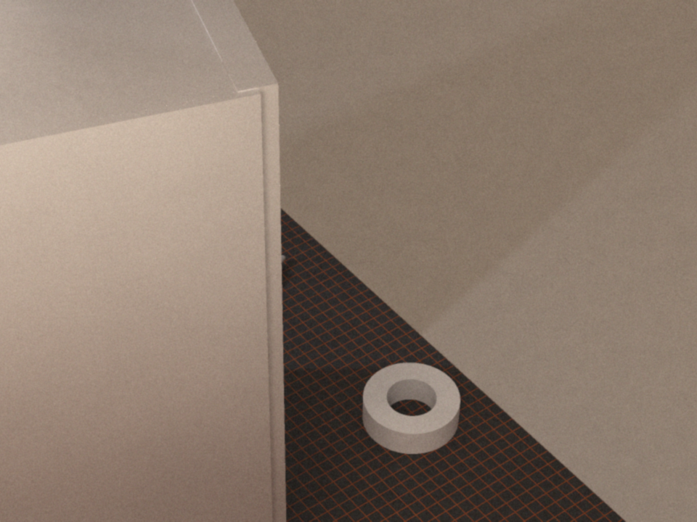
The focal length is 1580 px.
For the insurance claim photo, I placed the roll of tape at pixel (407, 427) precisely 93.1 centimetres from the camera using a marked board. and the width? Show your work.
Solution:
Distance from the camera = 93.1 cm (given)
Endpoints: (363, 406), (459, 410)
Size in the image = sqrt((459 - 363)**2 + (410 - 406)**2) = 96 px
Real size = distance from the camera * size in the image / focal length = 93.1 * 96 / 1580 = 5.7 cm
